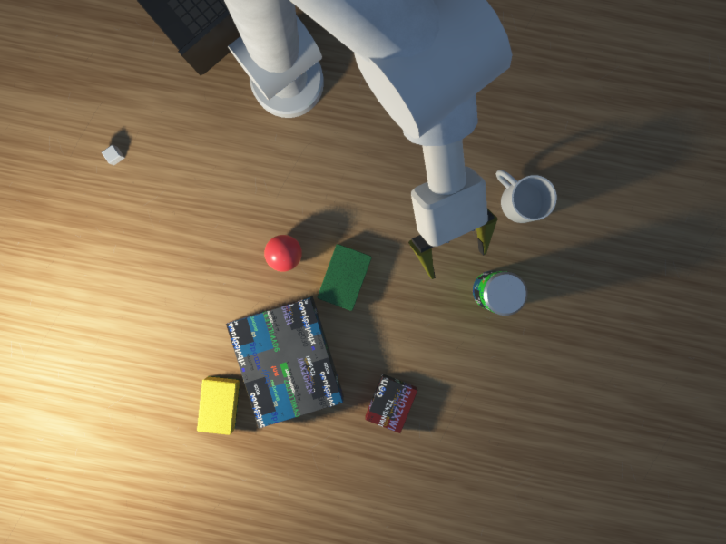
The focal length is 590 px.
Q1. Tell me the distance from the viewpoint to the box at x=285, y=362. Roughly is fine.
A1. 105 centimeters

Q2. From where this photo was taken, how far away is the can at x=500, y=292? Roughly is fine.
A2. 99 centimeters

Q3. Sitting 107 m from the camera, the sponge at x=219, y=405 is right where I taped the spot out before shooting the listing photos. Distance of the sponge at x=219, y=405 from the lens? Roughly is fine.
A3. Roughly 107 centimeters. The 107 m figure must have the wrong number or unit.

